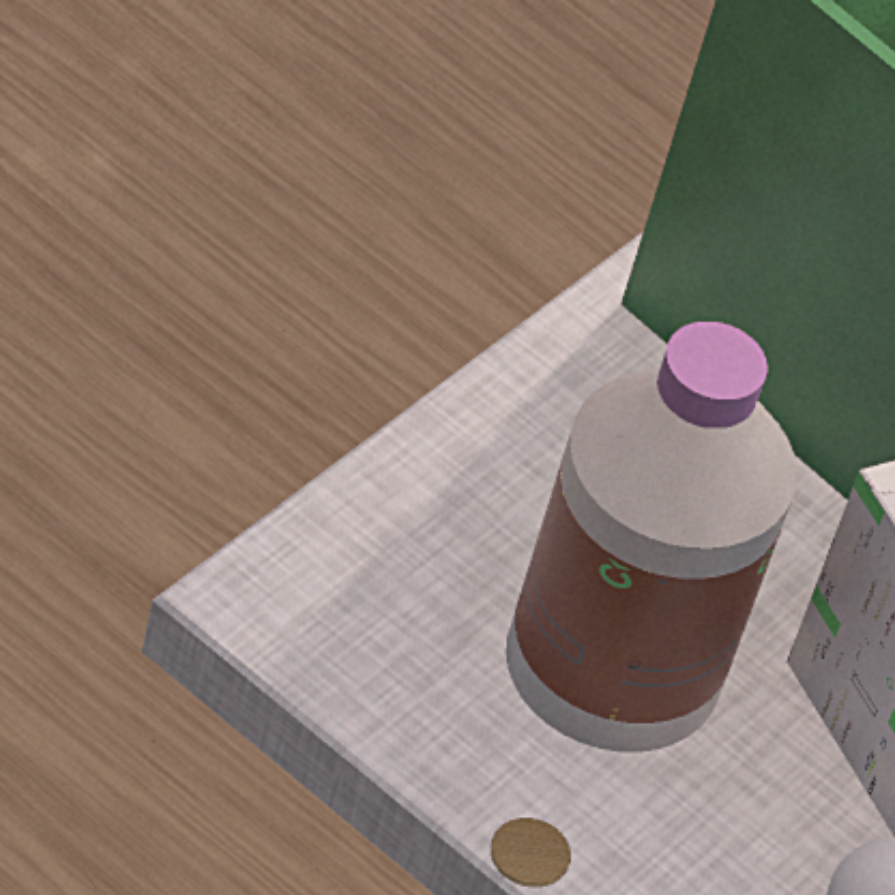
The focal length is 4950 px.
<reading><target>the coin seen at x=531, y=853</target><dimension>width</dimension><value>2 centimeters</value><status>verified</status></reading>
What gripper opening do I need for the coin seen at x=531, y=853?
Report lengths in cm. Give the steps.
Actual size ~ 2.0 cm (your figure)
No estimate is needed, so the answer is 2.0 cm.
